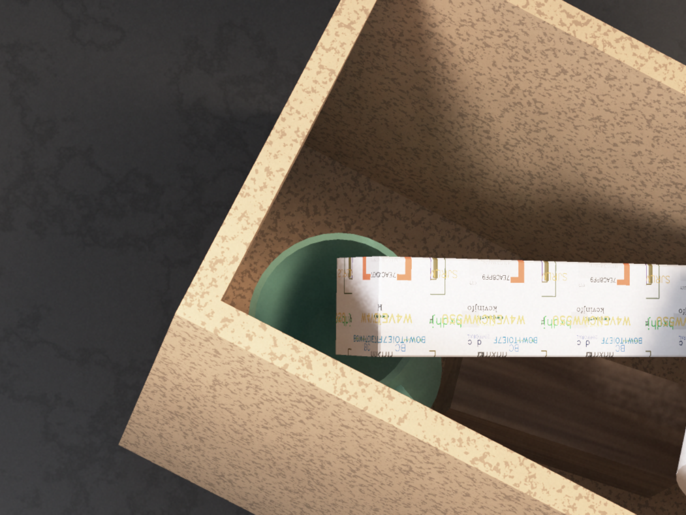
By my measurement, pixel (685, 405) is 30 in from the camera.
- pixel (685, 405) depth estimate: 30 in
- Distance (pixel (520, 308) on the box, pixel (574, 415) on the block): 5 in
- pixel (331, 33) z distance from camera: 24 in
